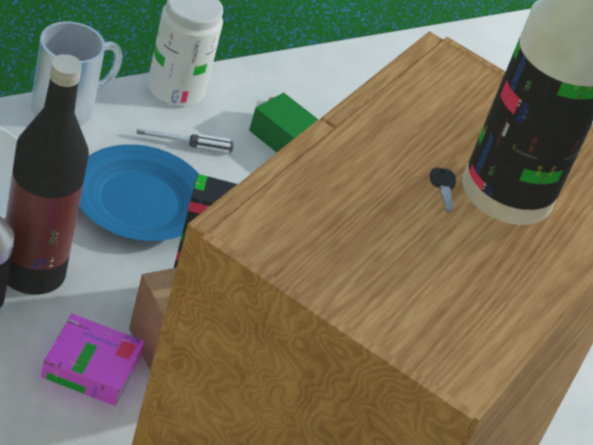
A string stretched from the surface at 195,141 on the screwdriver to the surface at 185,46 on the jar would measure 5 in.
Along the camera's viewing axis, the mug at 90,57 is 78 in out.
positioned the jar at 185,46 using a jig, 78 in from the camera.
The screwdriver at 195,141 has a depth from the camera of 78 in.
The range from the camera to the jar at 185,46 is 78 in.
